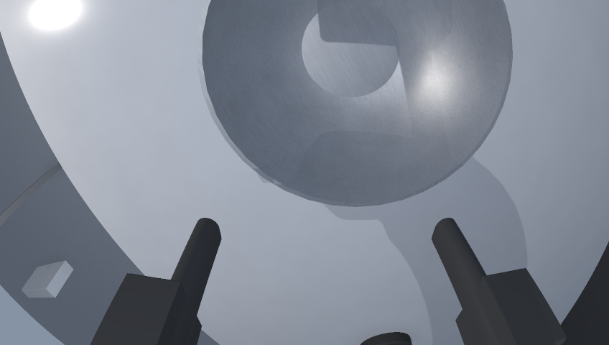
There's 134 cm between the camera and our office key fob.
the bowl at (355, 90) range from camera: 20 cm
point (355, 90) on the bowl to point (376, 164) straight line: 6 cm
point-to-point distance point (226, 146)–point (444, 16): 19 cm
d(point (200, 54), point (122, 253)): 158 cm
